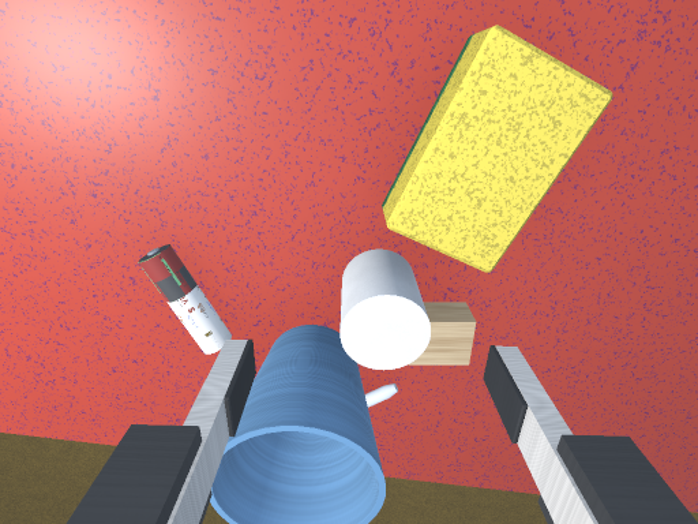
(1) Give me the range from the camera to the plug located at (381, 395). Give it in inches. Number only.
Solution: 9.8
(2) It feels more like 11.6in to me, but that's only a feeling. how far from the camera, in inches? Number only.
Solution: 9.8
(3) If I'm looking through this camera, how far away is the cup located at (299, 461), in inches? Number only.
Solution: 8.4
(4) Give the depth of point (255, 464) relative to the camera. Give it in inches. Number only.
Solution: 7.9
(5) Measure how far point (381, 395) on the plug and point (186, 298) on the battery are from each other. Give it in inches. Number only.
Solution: 5.3
